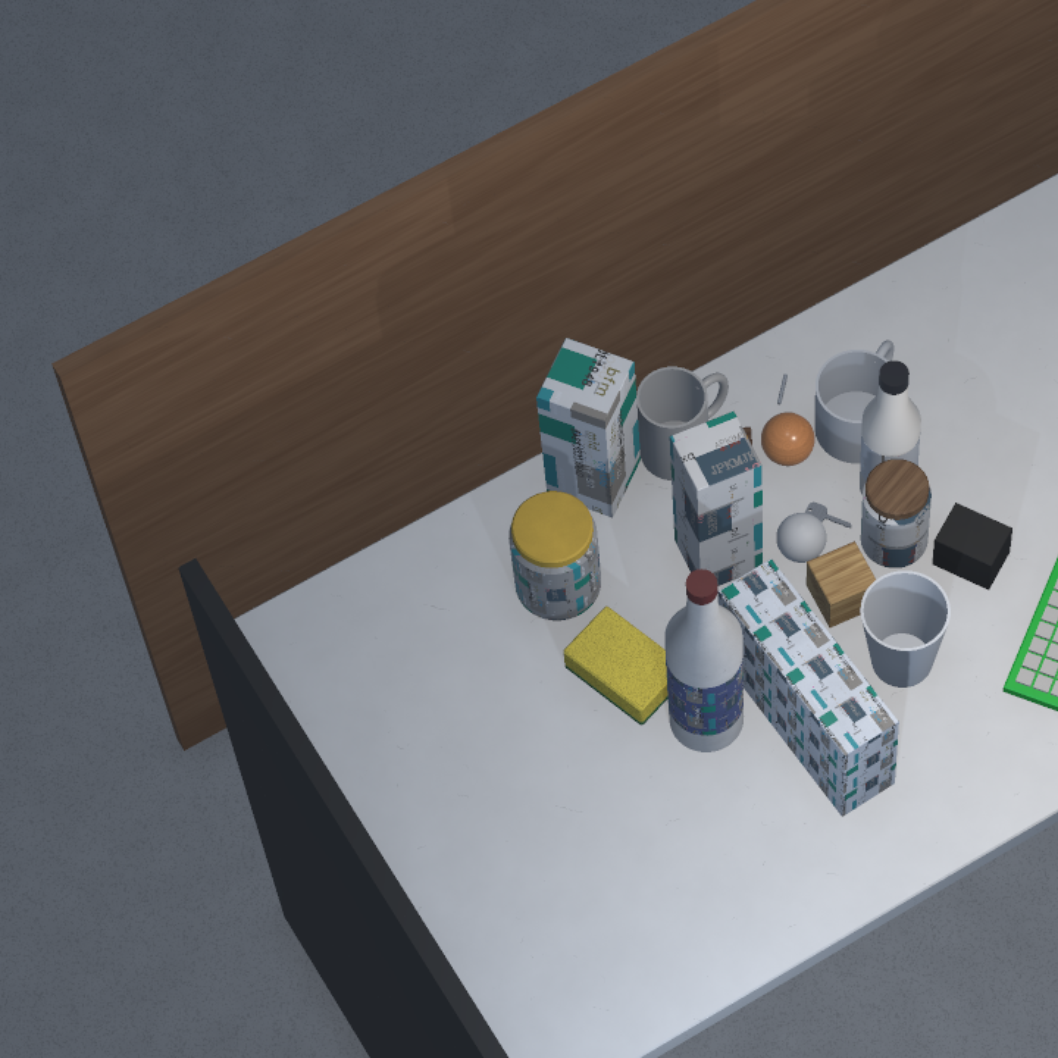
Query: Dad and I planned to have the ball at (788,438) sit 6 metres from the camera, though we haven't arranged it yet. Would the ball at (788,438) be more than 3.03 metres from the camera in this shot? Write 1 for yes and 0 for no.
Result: 1
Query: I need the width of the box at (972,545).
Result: 0.07 metres
